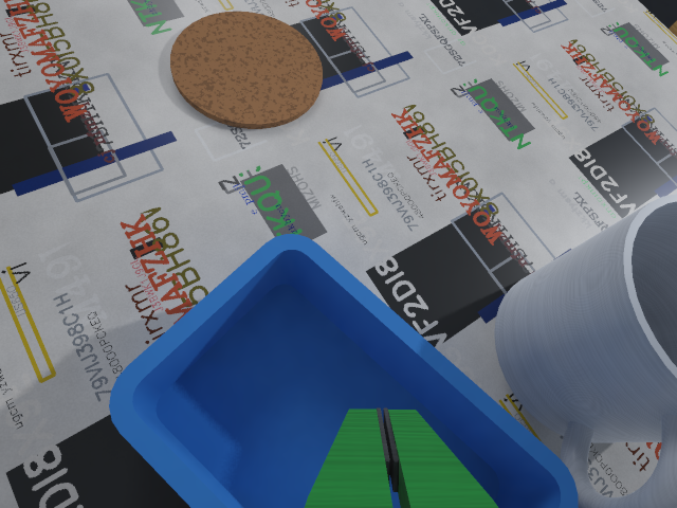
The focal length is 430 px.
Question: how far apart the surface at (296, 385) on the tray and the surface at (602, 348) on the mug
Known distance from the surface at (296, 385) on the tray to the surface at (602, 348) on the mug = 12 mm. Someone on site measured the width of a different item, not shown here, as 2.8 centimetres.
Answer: About 11.7 centimetres, going by the photo. Is 12 mm a typo?

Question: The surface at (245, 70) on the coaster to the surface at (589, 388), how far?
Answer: 23 centimetres.

